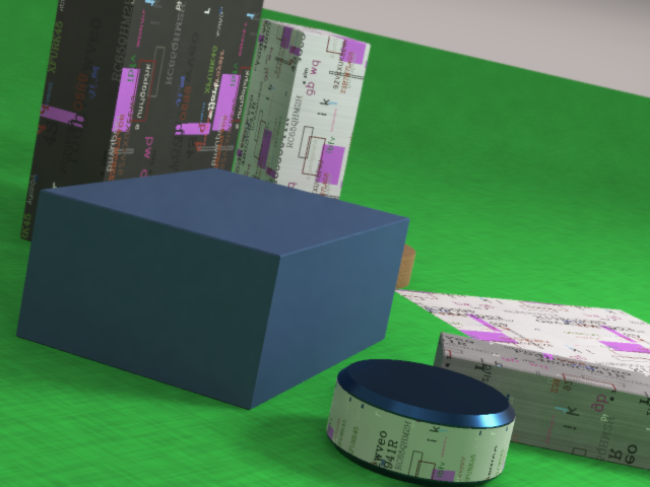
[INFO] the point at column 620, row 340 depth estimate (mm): 1006
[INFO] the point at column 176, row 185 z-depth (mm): 804
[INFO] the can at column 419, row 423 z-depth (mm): 616
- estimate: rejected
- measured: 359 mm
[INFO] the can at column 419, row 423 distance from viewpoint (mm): 359
